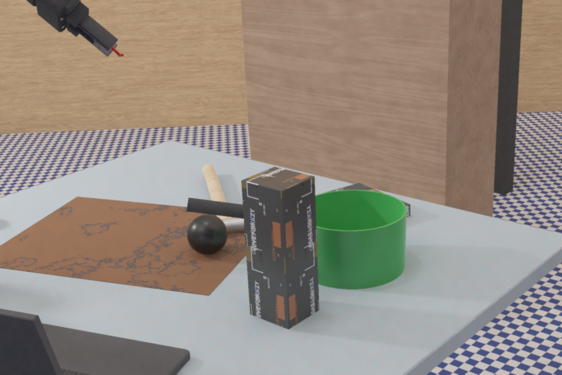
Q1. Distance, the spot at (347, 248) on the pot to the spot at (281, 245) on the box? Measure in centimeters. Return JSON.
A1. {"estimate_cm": 15.3}

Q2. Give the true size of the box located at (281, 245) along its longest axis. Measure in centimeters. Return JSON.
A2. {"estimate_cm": 21.9}

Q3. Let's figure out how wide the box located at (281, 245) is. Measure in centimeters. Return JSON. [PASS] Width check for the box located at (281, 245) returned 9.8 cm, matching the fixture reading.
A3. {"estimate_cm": 9.8}

